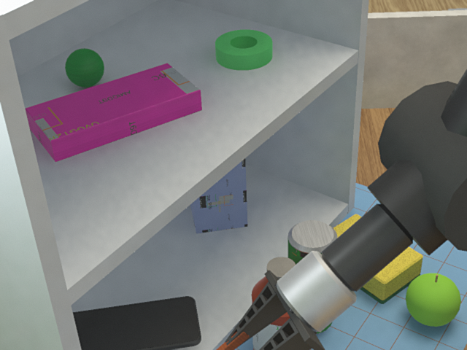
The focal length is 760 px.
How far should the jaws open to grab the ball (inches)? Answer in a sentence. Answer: The true width of the ball is 1.6 inches.
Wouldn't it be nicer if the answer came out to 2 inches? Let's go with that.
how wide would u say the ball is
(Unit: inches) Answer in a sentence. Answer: Width-wise, the ball comes in at 1.6 inches.
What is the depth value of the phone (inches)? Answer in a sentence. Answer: The camera sees the phone at a depth of 34.1 inches.
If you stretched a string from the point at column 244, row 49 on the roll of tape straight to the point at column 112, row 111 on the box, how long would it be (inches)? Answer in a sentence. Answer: From the point at column 244, row 49 on the roll of tape to the point at column 112, row 111 on the box it is 7.5 inches.
